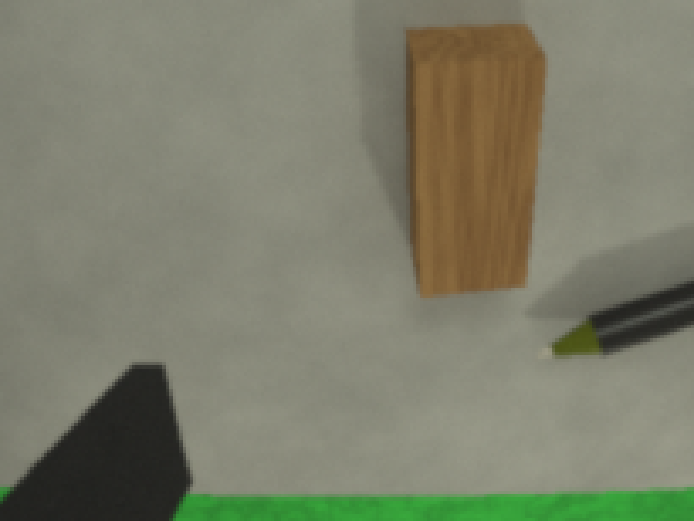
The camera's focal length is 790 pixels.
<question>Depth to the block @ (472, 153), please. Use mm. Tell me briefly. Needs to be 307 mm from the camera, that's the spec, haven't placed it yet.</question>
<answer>Roughly 221 mm.</answer>
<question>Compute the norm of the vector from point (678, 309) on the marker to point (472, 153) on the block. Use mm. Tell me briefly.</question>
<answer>Around 119 mm.</answer>
